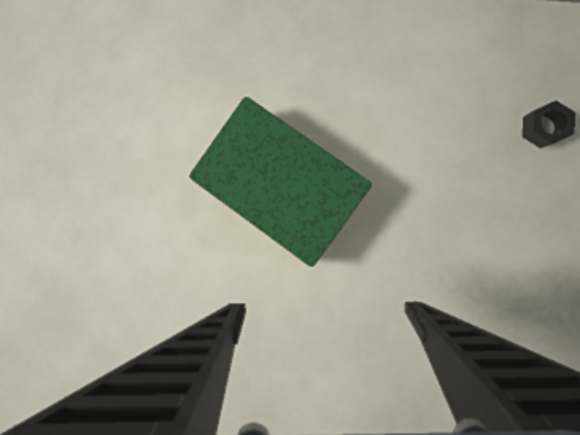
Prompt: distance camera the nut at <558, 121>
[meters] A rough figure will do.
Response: ~0.21 metres

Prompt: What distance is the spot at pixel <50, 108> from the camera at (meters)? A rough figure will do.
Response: ~0.27 metres

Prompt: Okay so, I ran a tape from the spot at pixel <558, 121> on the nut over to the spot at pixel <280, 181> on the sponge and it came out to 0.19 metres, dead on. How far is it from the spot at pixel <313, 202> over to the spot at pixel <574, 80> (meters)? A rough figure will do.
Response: ~0.2 metres

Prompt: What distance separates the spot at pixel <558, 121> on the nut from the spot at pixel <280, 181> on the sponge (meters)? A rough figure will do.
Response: 0.19 metres

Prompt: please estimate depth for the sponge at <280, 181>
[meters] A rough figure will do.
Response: ~0.2 metres

